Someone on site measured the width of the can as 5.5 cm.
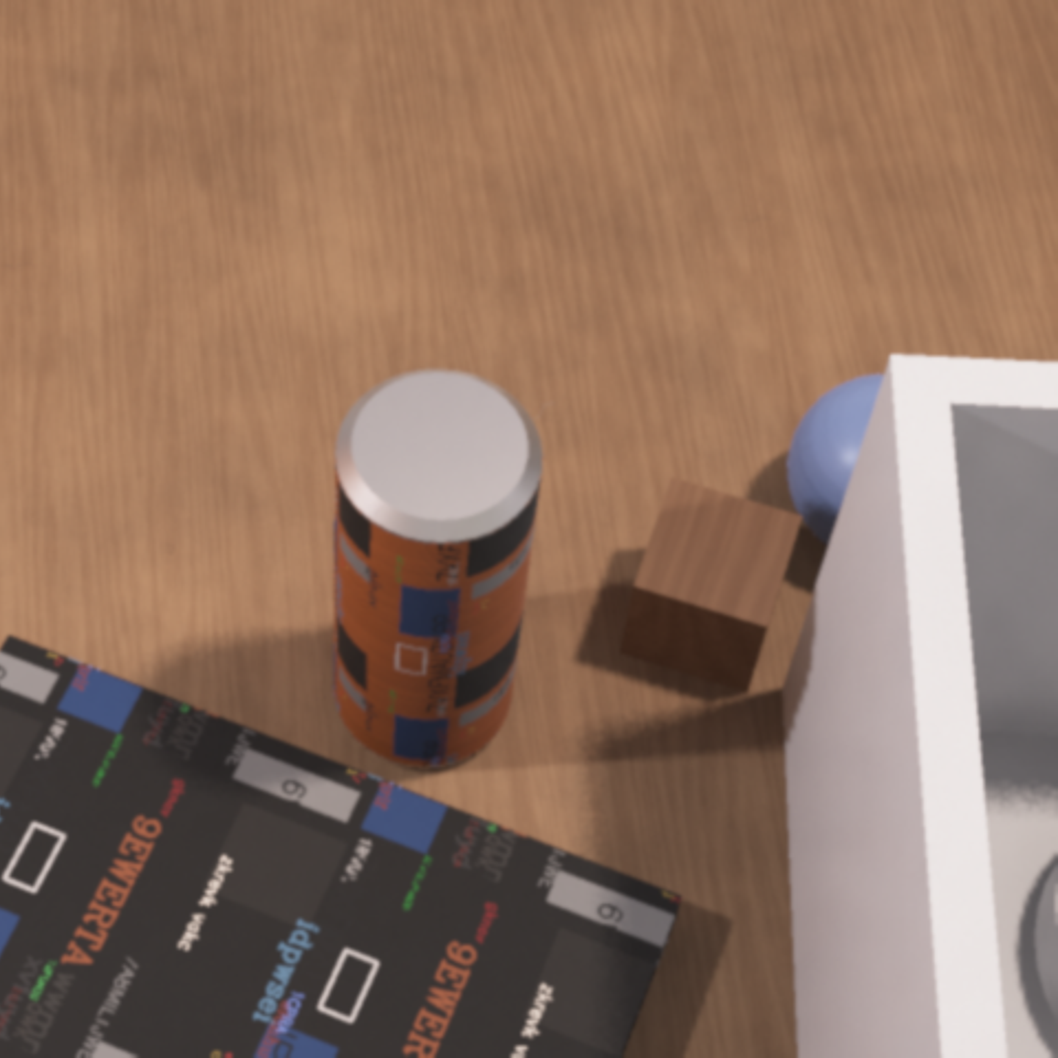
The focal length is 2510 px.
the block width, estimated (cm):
4.2
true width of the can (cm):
5.5
